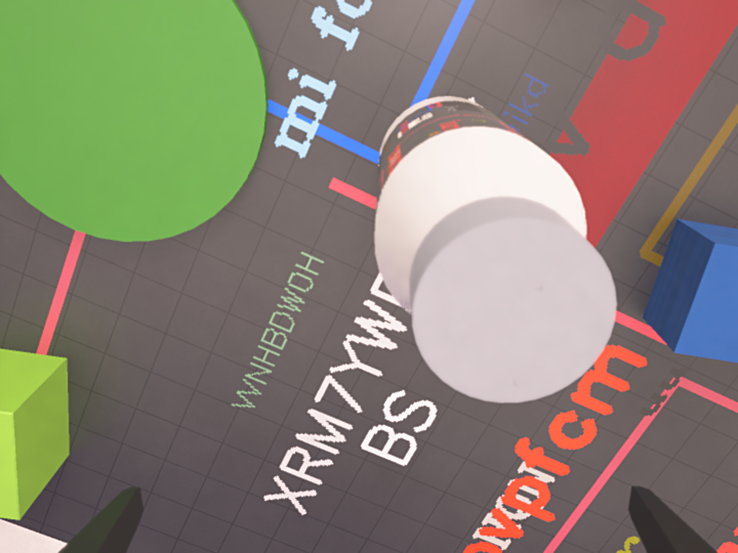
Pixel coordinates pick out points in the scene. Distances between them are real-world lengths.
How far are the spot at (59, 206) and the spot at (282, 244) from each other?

7.3 cm

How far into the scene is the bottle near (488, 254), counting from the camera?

9.1 cm

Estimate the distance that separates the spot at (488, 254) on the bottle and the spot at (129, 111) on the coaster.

14.8 cm

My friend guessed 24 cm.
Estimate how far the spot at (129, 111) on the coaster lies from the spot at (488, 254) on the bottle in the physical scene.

14.8 cm

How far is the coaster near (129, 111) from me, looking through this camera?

19.7 cm

